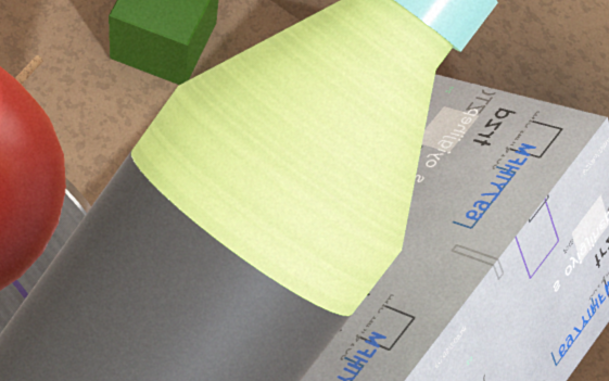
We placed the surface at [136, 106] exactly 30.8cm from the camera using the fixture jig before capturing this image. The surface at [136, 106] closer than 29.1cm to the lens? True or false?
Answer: false
